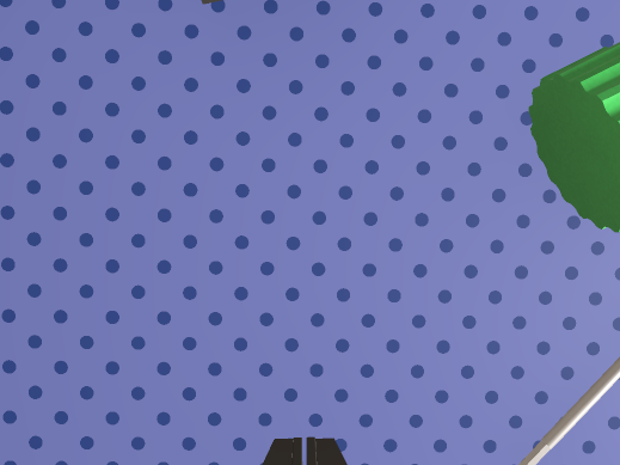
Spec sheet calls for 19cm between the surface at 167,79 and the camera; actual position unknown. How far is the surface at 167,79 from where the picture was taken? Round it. 14cm.
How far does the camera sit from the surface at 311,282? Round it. 15cm.
